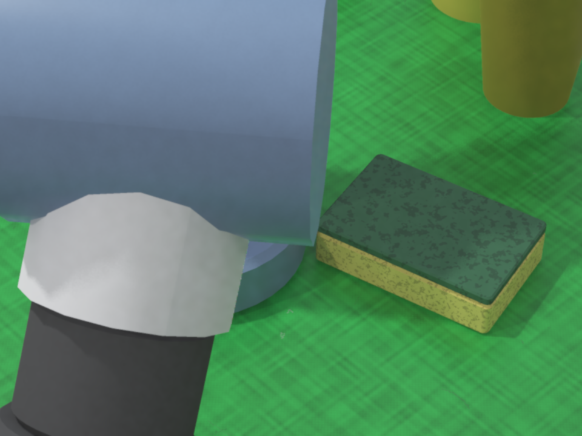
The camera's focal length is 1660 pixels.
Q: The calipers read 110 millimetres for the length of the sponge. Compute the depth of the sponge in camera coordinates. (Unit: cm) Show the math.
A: True size ≈ 11.0 cm (as stated)
Edges: (337, 199), (523, 281)
Apparent size = √((523 - 337)² + (281 - 199)²) = 203 px
Depth = focal length × true size / apparent size = 1660 × 11.0 / 203 = 90.0 cm
